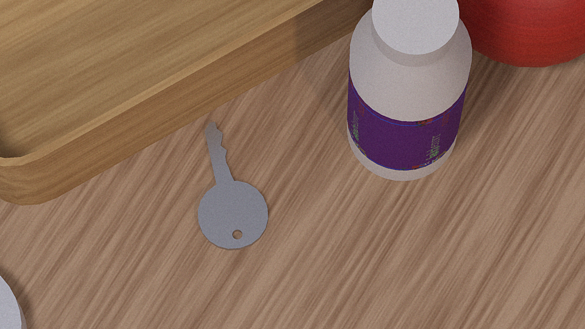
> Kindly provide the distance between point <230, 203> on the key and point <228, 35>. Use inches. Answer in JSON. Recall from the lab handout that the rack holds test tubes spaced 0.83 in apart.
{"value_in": 2.8}
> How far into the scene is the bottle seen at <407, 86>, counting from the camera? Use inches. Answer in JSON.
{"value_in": 31.3}
